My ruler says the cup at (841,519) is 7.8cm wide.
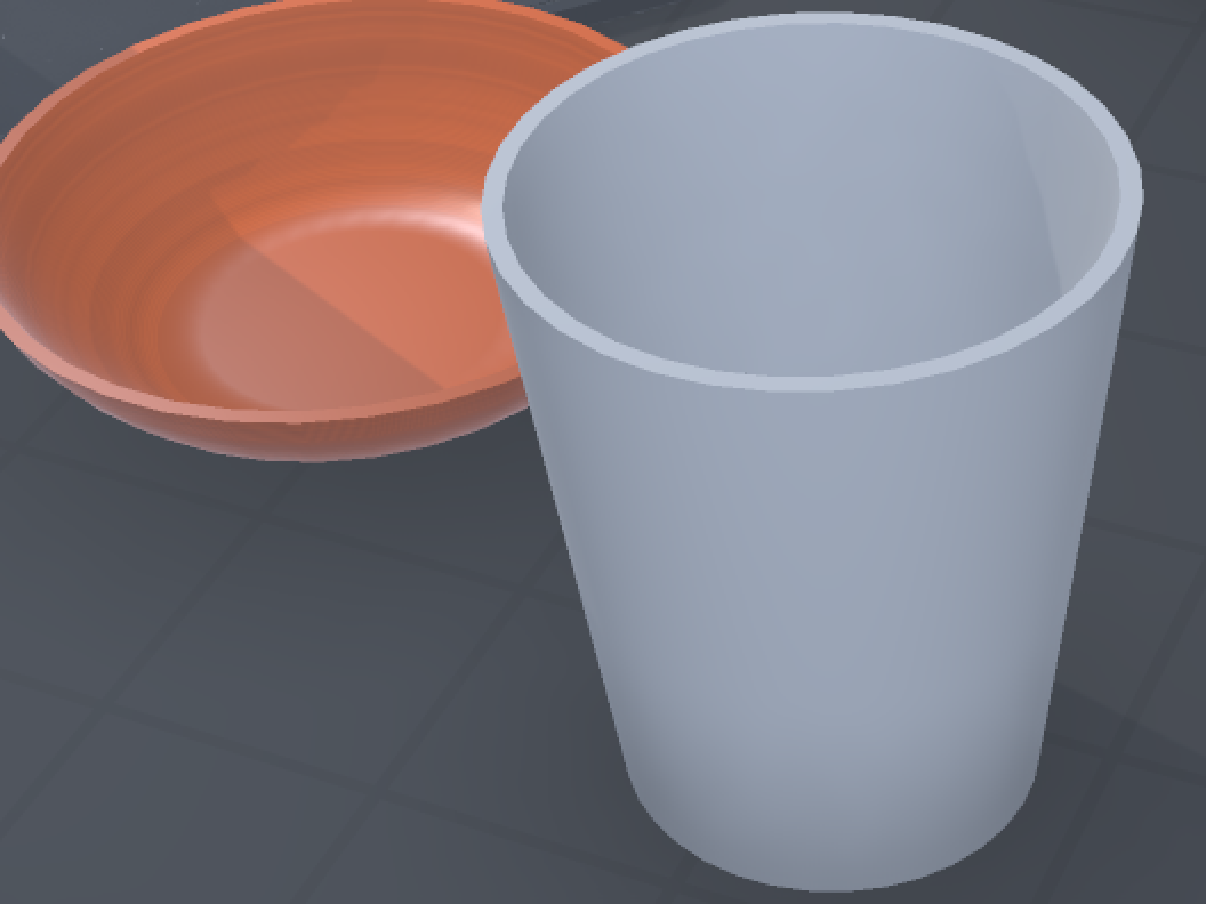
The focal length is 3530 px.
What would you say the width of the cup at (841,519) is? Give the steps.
Real size: about 7.8 cm (given)
No estimate is needed, so the answer is 7.8 cm.
